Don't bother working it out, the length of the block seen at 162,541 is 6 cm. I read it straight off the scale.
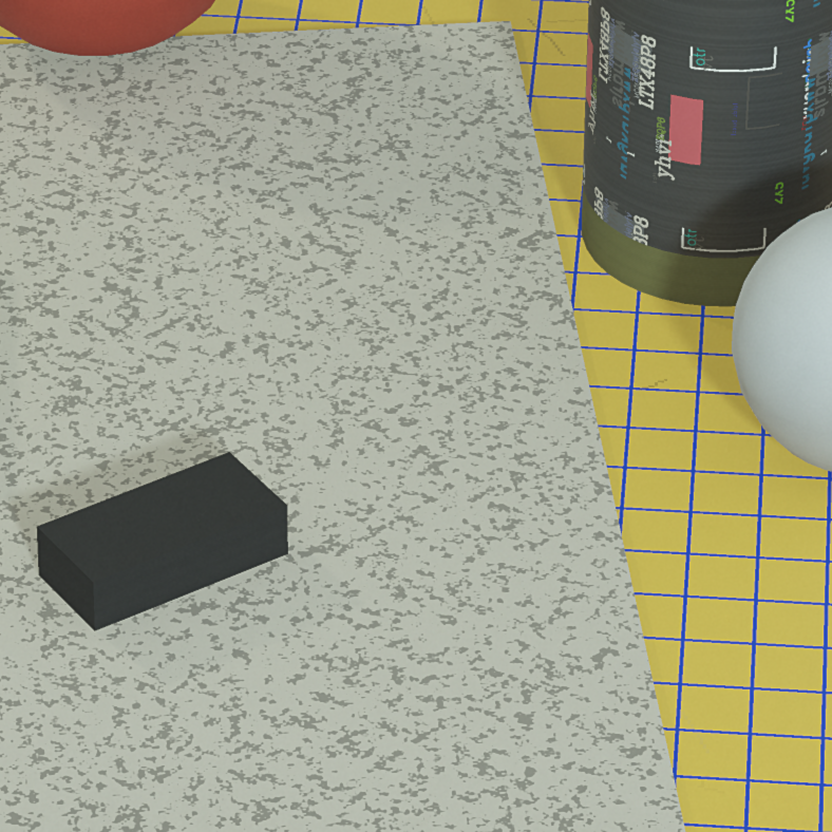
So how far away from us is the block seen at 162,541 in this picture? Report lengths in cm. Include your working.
Actual size ≈ 6.0 cm (from the question)
Endpoints: (49, 585), (275, 495)
Size in the image = sqrt((275 - 49)^2 + (585 - 495)^2) = 243 px
Focal length ≈ 5280 px
Depth = focal length * actual size / size in the image = 5280 * 6.0 / 243 = 130.4 cm
